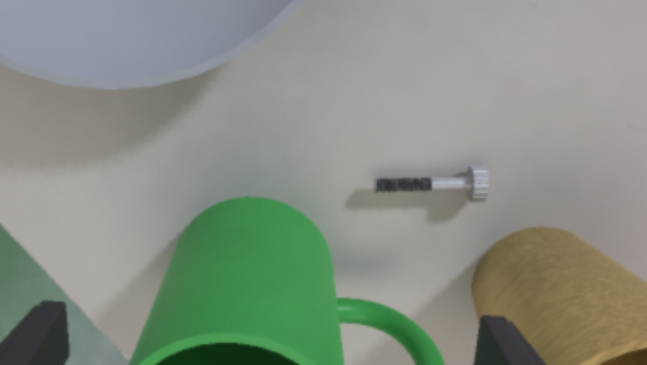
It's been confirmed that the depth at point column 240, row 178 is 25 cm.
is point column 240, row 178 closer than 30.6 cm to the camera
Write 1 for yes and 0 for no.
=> 1
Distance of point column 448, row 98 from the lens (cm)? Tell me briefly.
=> 24.4 cm from the camera.
